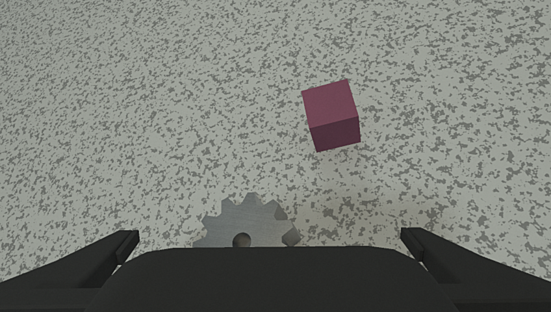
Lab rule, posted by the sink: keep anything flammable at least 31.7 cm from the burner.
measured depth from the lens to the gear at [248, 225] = 16.8 cm
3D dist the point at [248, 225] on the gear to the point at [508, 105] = 15.2 cm
